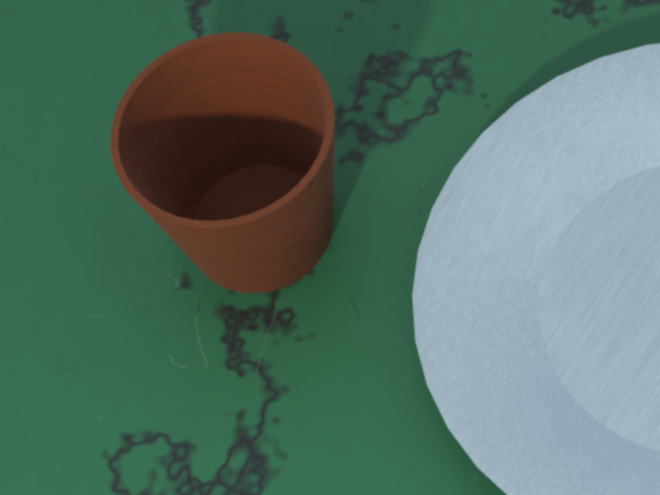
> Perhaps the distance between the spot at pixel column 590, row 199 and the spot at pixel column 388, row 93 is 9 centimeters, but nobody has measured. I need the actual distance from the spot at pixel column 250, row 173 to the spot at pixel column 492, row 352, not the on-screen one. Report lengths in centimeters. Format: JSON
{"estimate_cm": 13.2}
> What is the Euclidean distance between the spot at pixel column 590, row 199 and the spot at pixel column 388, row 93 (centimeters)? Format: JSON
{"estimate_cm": 9.9}
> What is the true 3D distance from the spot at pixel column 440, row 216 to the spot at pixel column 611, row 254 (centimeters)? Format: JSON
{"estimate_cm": 6.7}
